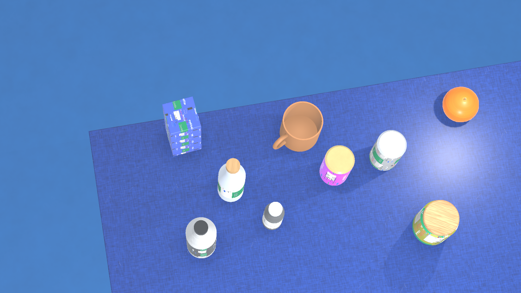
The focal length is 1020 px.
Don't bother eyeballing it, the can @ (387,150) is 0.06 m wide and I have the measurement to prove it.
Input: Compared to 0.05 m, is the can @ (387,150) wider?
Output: Yep
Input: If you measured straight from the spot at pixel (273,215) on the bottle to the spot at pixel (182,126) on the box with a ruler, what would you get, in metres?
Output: 0.26
